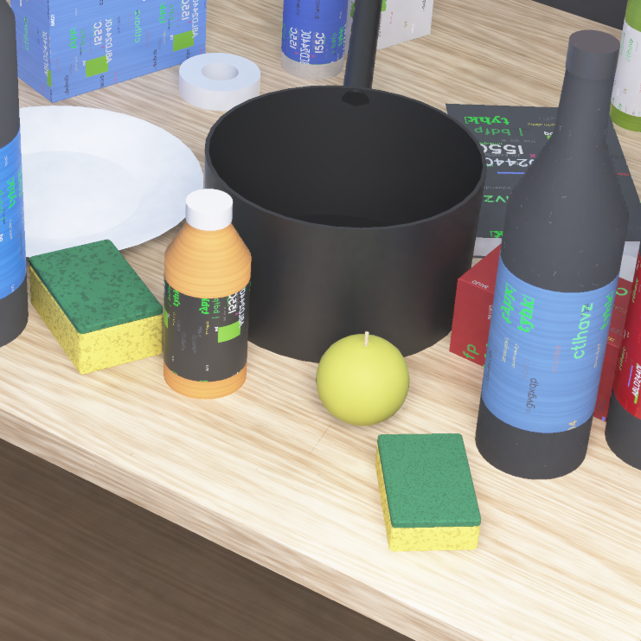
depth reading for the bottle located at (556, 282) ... 43.9 in.
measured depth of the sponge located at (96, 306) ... 49.1 in.
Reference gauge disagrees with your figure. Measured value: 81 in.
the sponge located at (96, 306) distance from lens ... 81 in.
